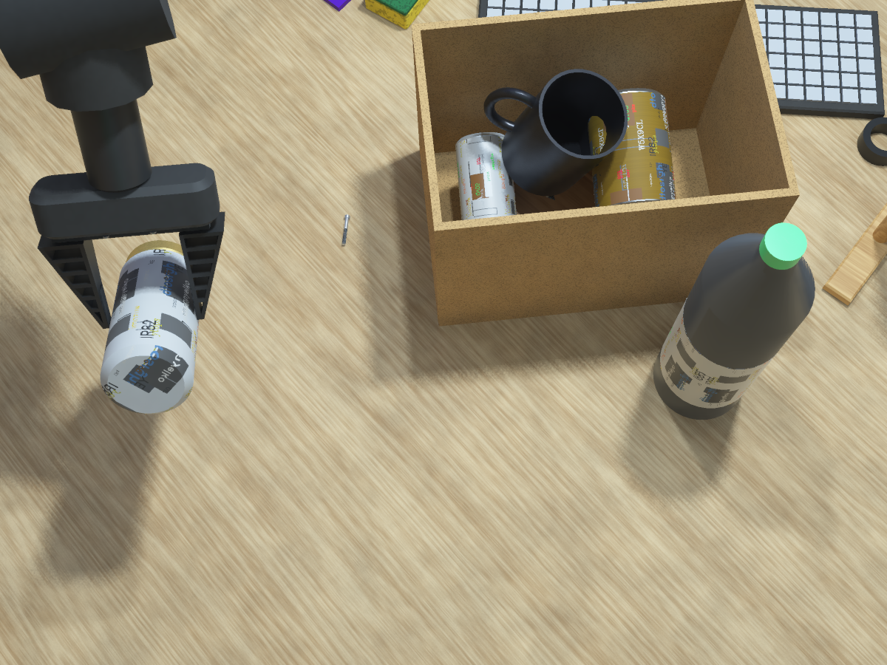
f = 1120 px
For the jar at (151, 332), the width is 65 mm.
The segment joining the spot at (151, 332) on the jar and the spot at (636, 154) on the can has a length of 458 mm.
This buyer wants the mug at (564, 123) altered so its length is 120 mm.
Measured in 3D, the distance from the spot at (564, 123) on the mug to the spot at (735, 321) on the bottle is 314 mm.
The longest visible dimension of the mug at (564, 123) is 124 mm.
